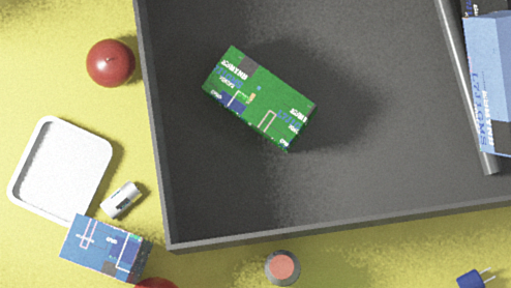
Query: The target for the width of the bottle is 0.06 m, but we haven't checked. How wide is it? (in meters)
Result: Approx. 0.05 m
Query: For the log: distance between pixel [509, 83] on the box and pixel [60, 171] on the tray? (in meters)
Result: Approx. 0.61 m
